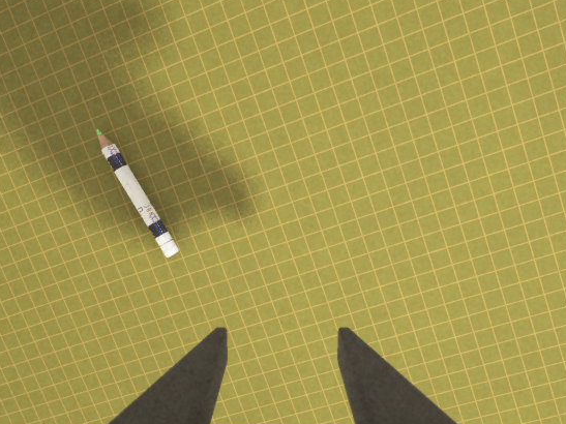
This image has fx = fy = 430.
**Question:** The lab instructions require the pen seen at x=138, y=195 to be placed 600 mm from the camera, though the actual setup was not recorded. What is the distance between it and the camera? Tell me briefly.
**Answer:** Maybe 311 mm.

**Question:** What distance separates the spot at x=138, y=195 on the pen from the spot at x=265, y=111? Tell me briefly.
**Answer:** My estimate is 111 mm.

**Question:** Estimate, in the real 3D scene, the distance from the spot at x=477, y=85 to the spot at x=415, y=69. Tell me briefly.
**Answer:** It's about 42 mm.

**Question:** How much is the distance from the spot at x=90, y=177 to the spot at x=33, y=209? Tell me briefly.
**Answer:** Estimated: 55 mm.

